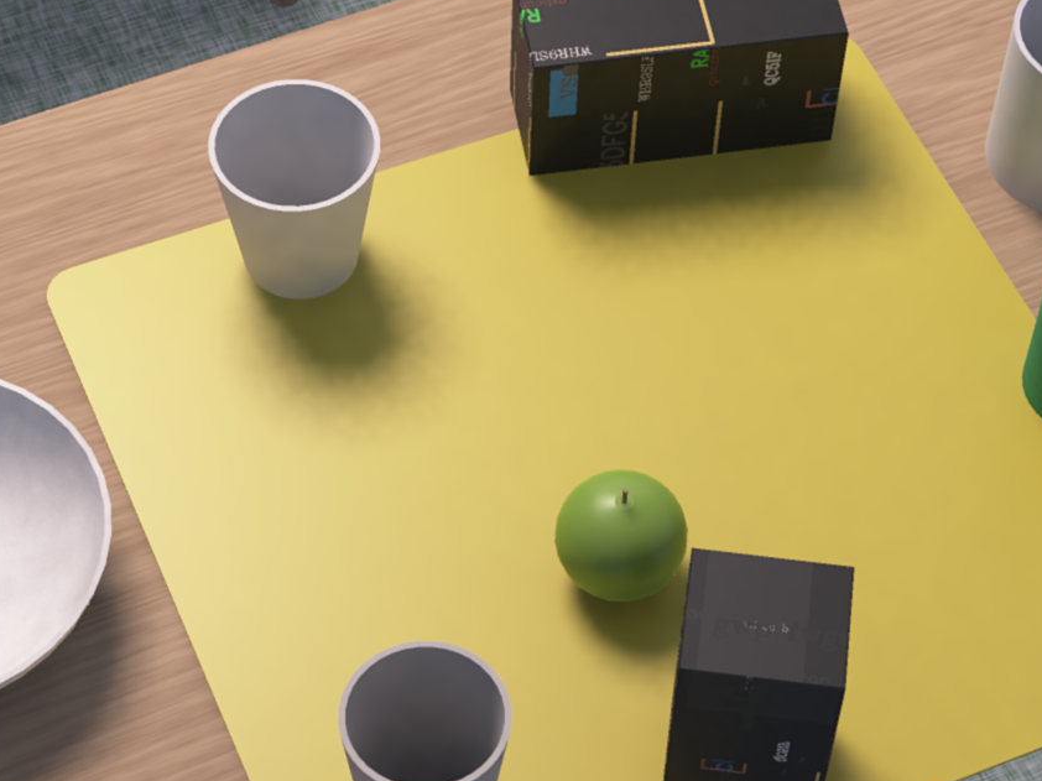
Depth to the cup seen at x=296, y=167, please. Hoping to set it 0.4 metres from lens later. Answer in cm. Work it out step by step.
True size ≈ 8.1 cm
Endpoints: (228, 211), (376, 162)
Size in the image = sqrt((376 - 228)^2 + (211 - 162)^2) = 156 px
Focal length ≈ 3010 px
Depth = focal length * true size / size in the image = 3010 * 8.1 / 156 = 156.3 cm
